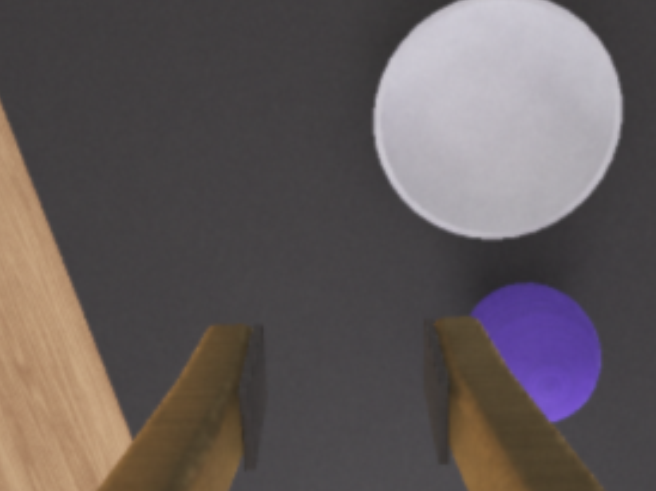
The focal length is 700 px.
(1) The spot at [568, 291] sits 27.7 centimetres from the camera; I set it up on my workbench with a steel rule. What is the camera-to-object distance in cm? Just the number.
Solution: 27.7
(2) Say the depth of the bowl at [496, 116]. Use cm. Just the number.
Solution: 25
